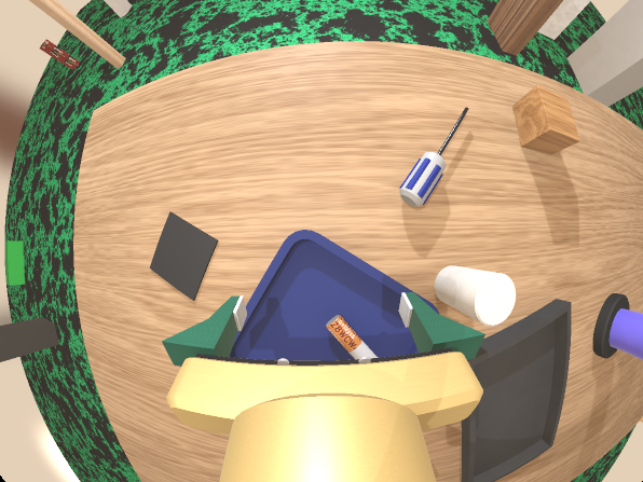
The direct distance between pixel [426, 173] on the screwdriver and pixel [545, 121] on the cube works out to 0.13 metres.
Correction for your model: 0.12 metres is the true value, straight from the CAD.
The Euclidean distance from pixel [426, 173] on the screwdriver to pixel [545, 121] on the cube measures 0.12 metres.
